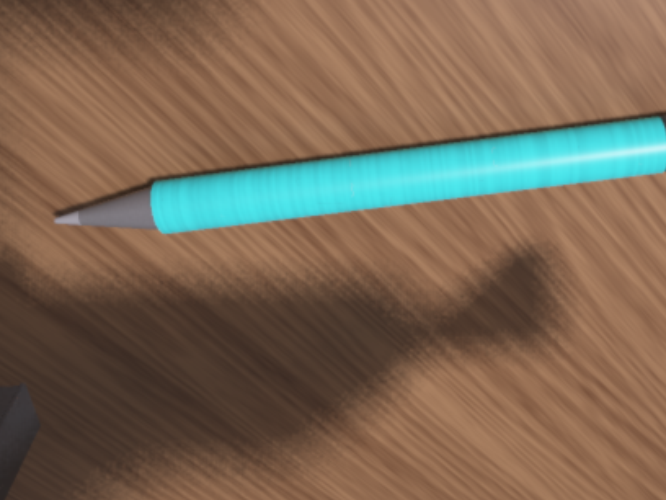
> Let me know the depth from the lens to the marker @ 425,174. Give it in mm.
about 157 mm
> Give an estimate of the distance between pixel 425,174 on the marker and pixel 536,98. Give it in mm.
about 28 mm
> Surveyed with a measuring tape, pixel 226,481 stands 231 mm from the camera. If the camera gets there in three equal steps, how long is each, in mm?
77 mm
